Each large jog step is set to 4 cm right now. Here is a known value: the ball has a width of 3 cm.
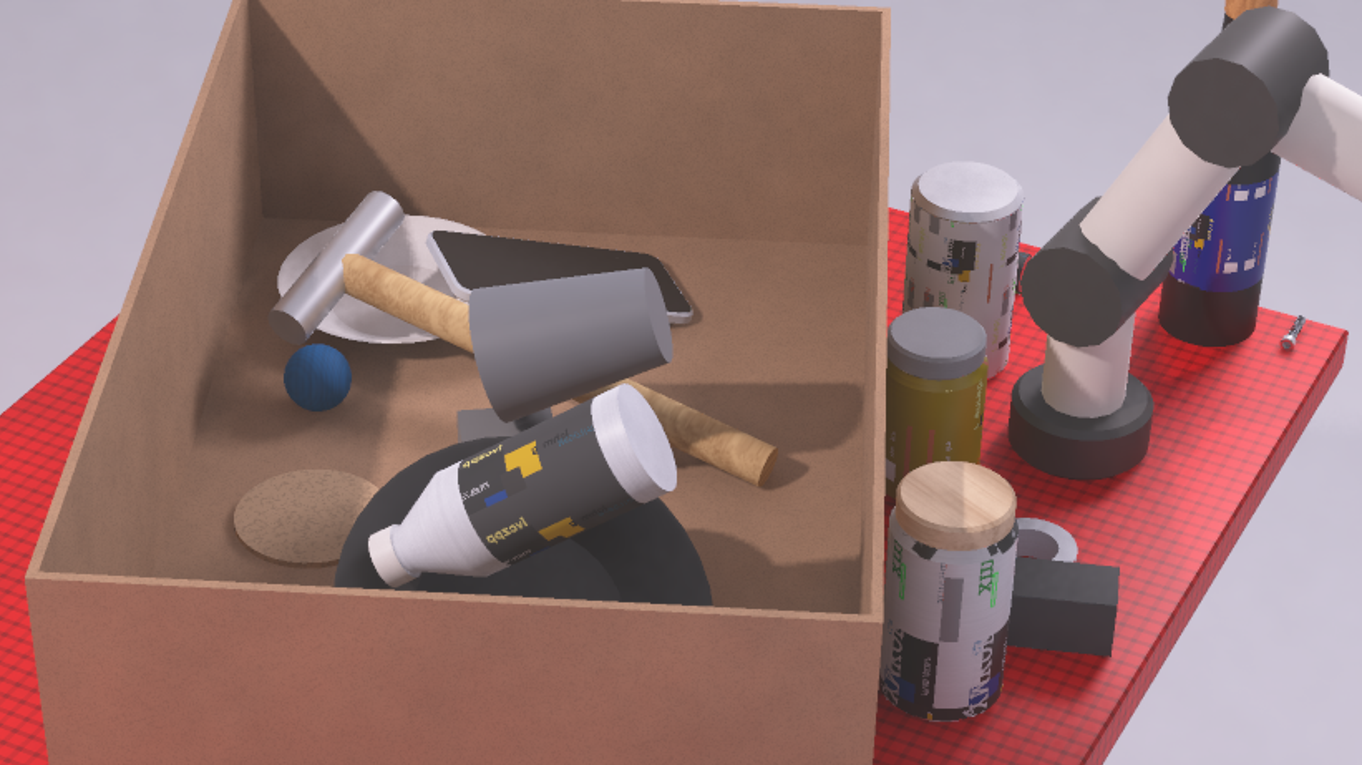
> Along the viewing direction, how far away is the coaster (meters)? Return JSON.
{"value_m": 1.41}
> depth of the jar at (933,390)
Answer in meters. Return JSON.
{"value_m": 1.38}
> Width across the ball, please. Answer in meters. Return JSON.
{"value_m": 0.03}
